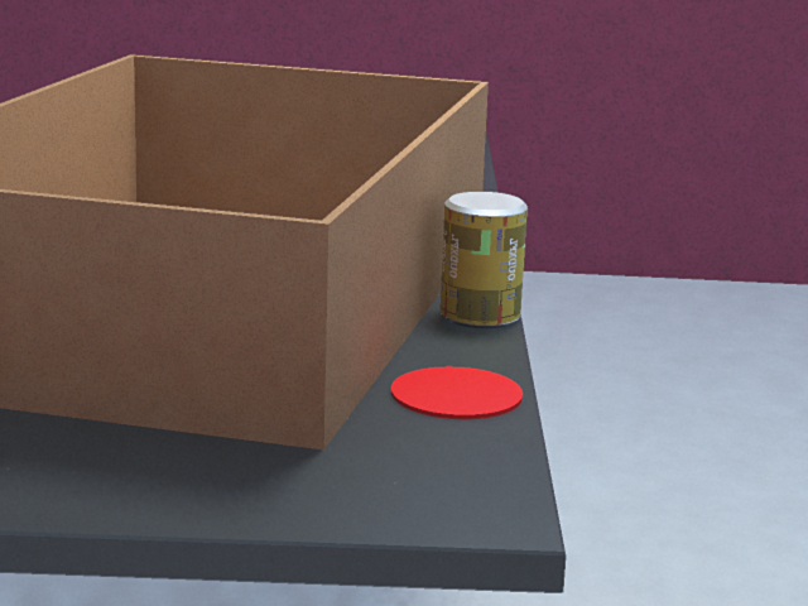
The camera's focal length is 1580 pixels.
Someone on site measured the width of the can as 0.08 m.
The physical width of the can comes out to 0.08 m.
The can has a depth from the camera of 1.55 m.
